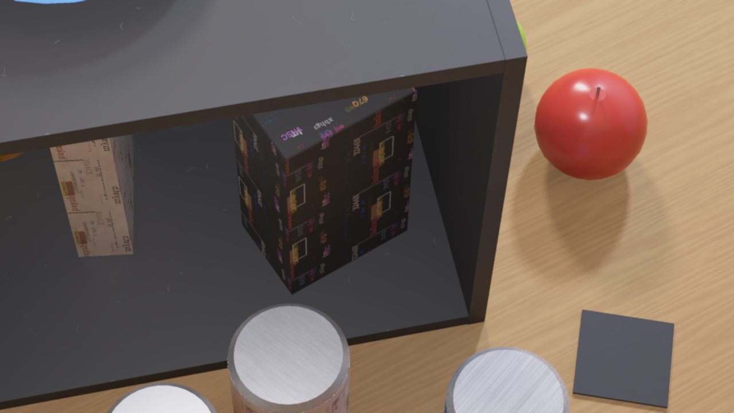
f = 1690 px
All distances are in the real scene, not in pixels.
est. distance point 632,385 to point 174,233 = 33.1cm
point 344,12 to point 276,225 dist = 22.7cm
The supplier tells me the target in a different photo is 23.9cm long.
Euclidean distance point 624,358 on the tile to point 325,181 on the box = 24.8cm
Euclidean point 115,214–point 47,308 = 8.5cm
